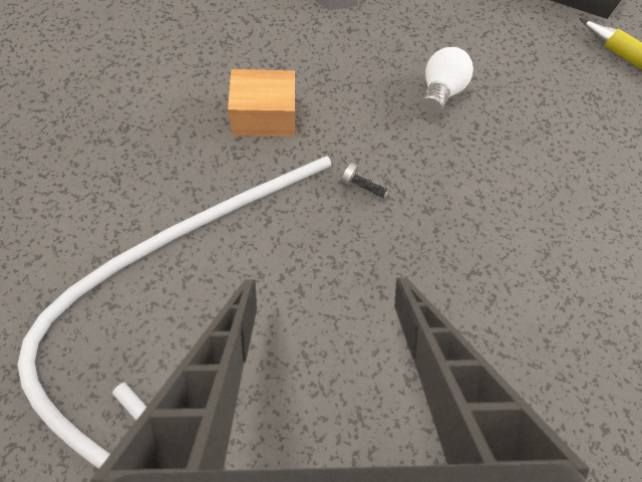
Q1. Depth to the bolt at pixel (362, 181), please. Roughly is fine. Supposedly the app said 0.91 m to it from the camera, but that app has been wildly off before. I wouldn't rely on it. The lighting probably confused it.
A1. 0.21 m

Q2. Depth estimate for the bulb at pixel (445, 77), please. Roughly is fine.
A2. 0.23 m

